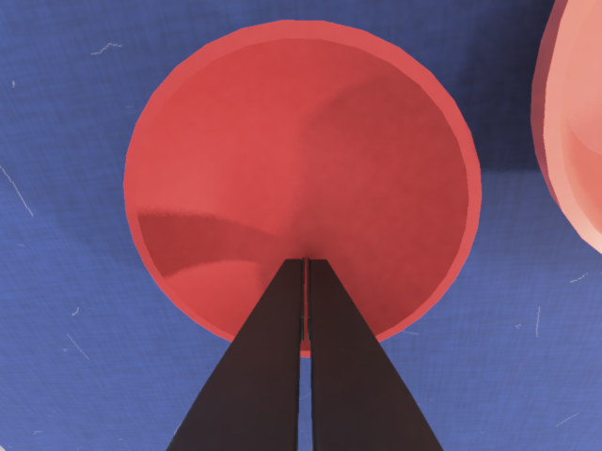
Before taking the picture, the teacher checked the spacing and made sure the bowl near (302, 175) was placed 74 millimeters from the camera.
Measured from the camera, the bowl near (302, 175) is 74 millimeters away.
